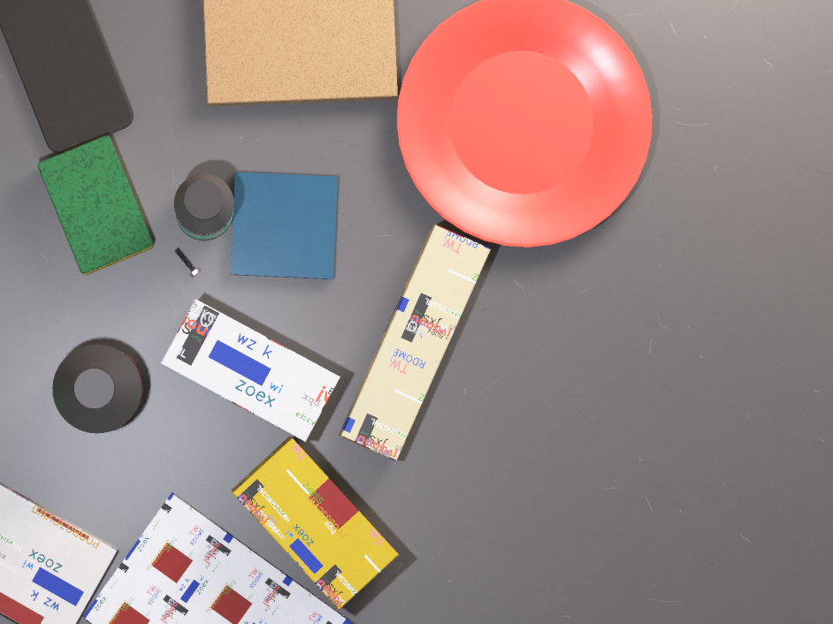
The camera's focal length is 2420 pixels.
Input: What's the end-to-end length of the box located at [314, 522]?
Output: Maybe 0.12m.
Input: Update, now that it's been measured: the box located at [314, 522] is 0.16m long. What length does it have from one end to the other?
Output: It's 0.16m long.
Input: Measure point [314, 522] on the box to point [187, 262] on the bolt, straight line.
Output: 0.31m
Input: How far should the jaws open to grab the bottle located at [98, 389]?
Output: 0.09m wide.
